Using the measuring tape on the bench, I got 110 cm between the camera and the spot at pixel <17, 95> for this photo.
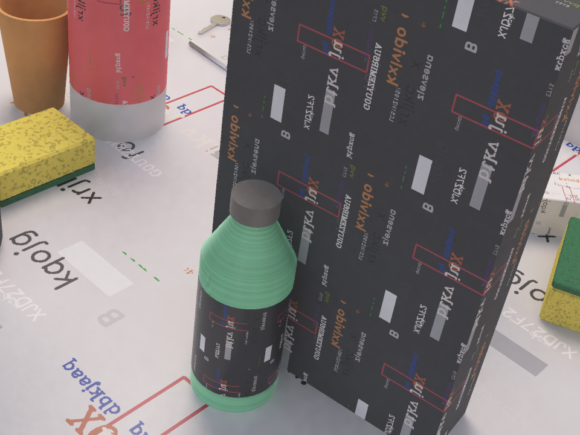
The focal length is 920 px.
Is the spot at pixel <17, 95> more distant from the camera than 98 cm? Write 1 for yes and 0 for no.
1
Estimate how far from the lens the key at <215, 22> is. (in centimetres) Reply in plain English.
135.2 cm from the camera.
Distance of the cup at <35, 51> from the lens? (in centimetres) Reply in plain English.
That's 105.2 cm.
